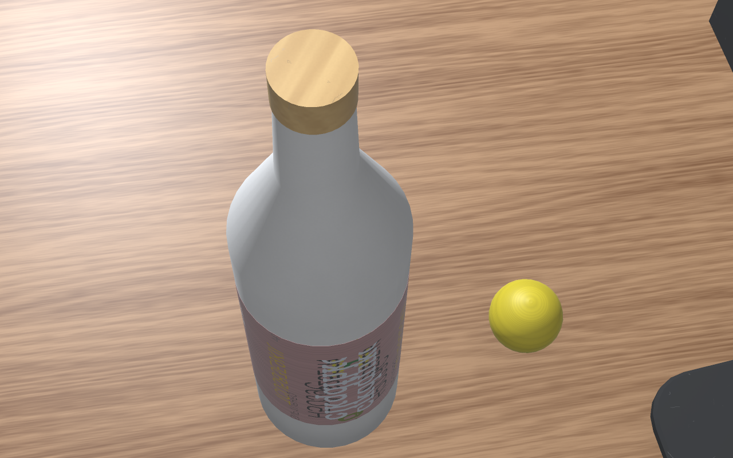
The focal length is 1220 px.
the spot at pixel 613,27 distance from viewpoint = 30.2 in
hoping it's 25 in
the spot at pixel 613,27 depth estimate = 30.2 in
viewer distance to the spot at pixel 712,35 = 30.2 in
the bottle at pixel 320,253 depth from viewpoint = 18.1 in
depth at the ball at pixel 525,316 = 25.2 in
